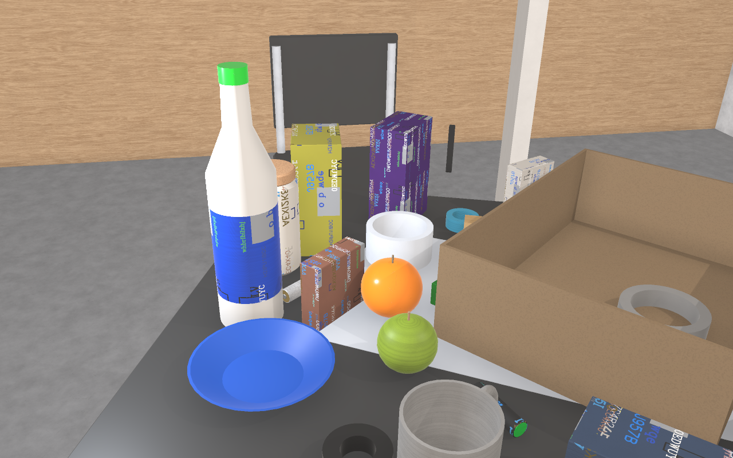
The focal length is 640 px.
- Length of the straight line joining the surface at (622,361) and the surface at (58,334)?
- 1895mm
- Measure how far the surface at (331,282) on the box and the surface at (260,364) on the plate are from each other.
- 123mm
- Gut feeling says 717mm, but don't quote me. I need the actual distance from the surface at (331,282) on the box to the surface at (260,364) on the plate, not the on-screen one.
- 123mm
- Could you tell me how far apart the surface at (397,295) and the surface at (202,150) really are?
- 2895mm
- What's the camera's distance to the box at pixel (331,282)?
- 743mm
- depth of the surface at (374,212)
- 988mm
